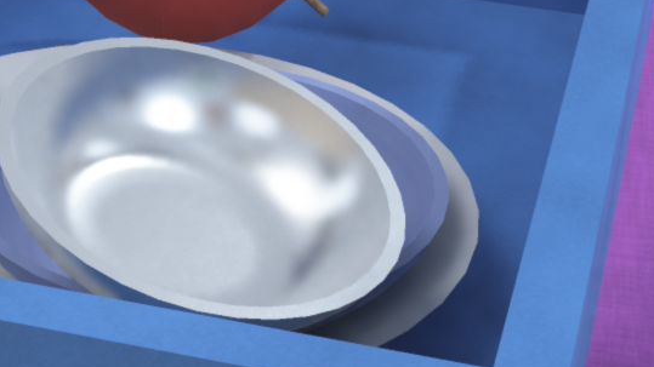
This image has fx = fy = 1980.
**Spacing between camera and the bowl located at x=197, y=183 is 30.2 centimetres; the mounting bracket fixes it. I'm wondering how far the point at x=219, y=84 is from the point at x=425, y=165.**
Around 4.1 centimetres.

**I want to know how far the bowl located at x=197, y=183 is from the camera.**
30.2 centimetres.

